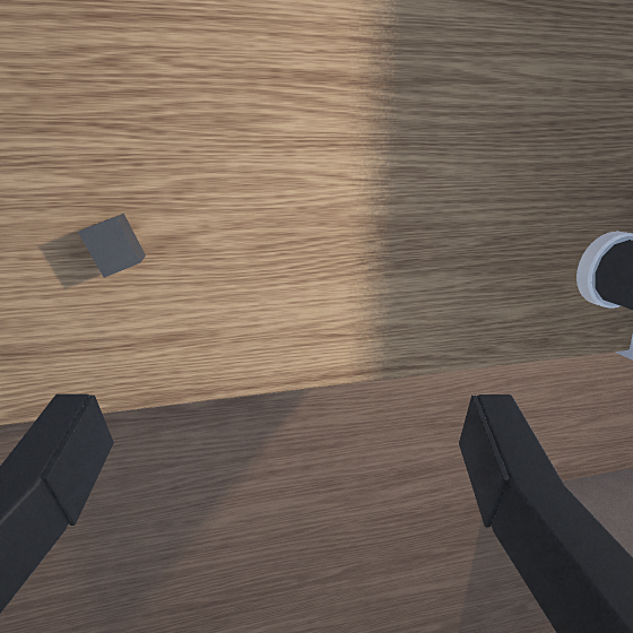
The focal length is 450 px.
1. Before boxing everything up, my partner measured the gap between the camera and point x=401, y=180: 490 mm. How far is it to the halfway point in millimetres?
245mm
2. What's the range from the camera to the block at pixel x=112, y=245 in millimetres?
roughly 406mm
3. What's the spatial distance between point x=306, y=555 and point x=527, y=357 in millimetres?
roughly 1346mm
